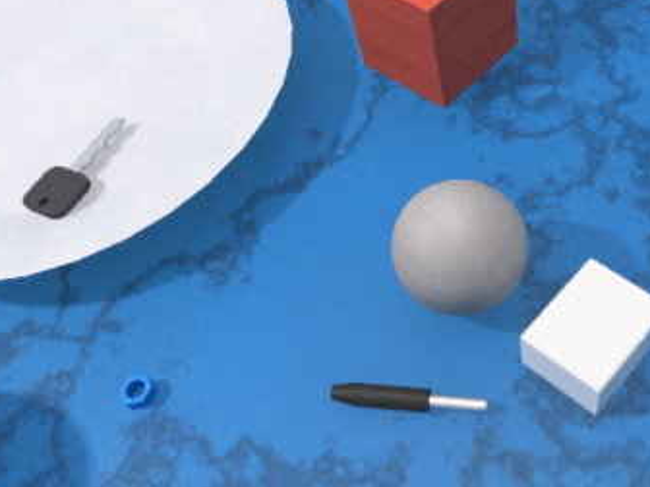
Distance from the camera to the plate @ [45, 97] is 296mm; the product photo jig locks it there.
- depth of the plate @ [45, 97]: 296mm
